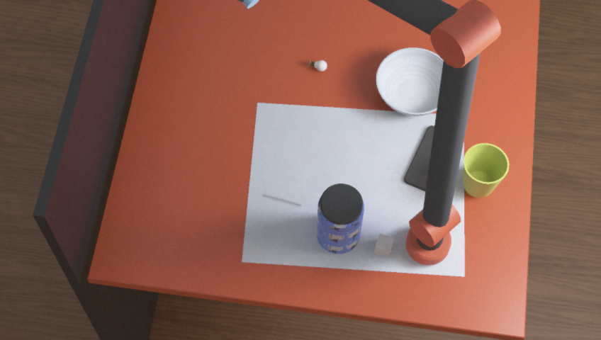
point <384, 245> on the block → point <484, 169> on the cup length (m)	0.27
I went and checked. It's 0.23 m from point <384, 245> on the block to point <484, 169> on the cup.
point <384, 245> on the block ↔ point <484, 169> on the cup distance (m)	0.23
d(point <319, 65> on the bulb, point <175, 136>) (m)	0.29
